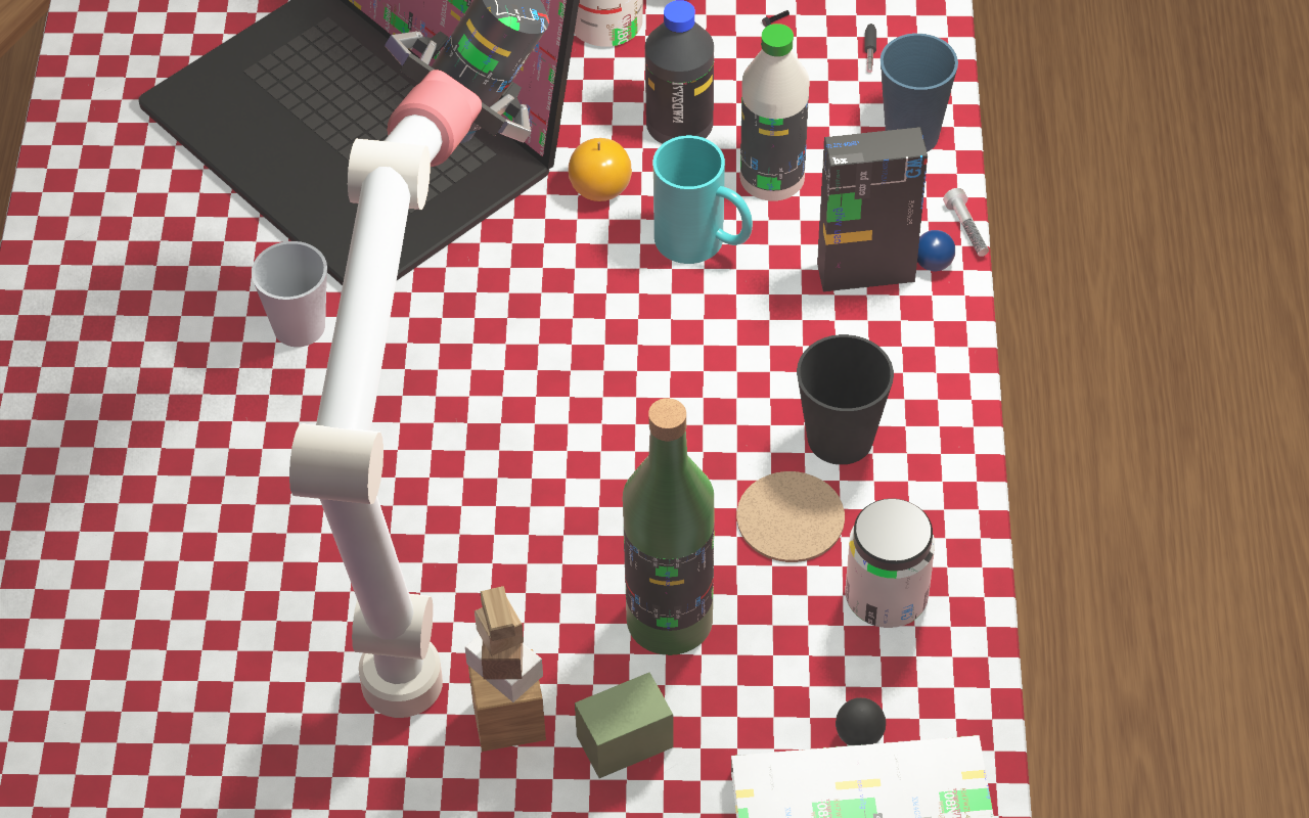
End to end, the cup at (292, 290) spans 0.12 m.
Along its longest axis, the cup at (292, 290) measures 0.12 m.
